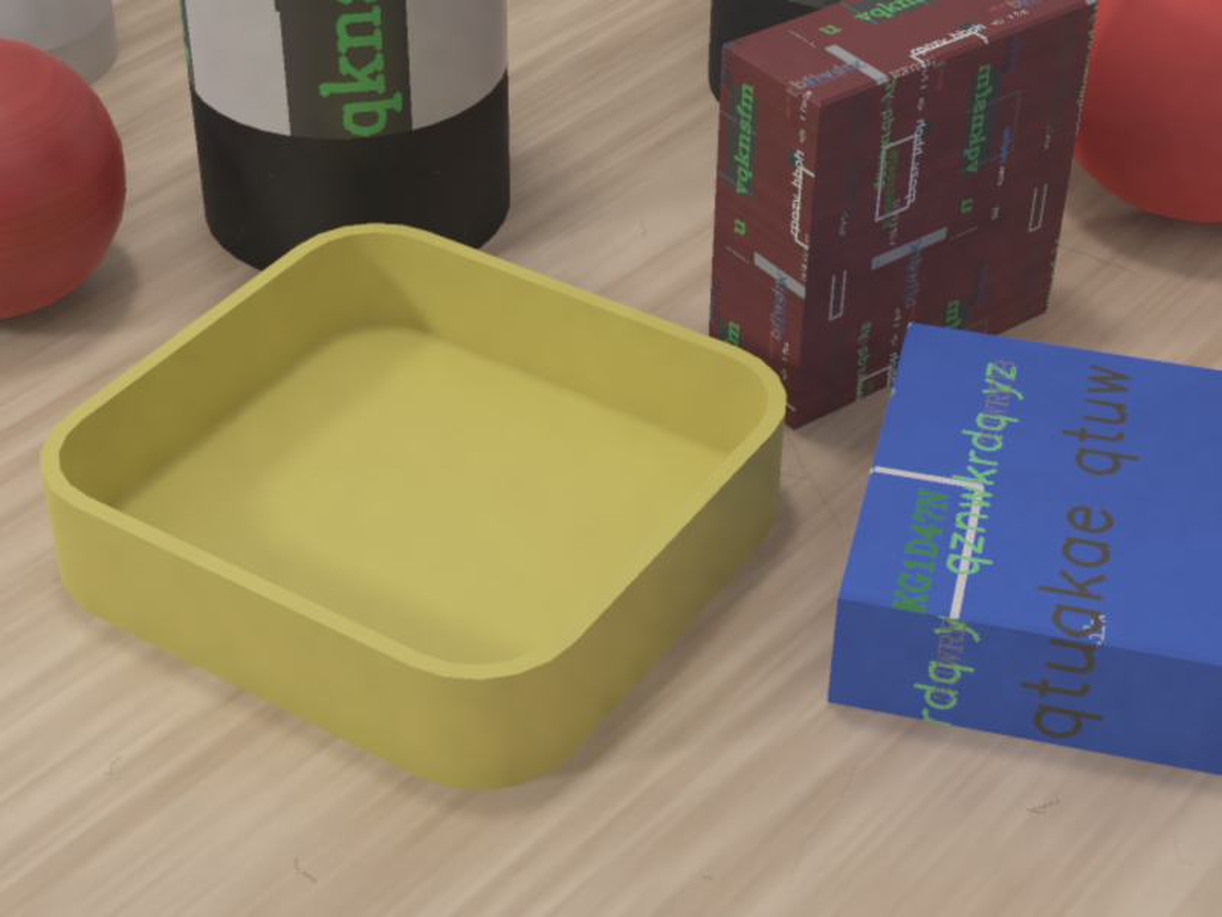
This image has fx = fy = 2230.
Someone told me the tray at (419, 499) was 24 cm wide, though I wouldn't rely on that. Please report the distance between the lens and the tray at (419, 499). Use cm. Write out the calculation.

Real span ≈ 12.4 cm
Edges: (155, 351), (692, 619)
Span in the image = √((692 - 155)² + (619 - 351)²) = 600 px
Distance from the camera = focal length × real span / span in the image = 2230 × 12.4 / 600 = 46.1 cm
